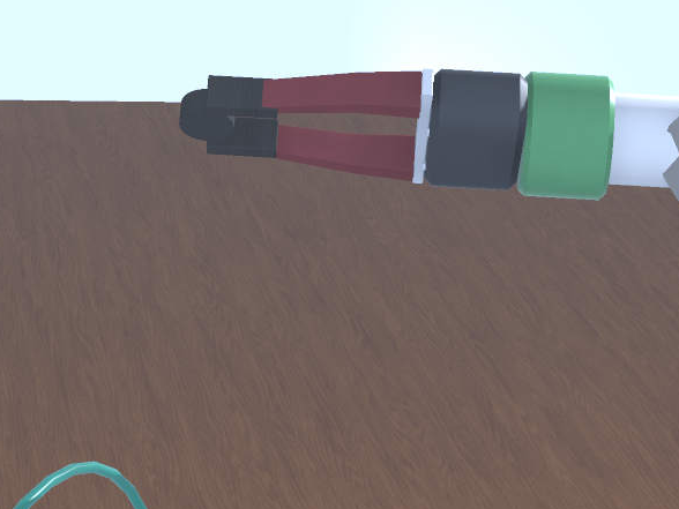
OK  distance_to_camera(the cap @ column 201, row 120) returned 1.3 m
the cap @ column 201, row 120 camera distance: 1.3 m
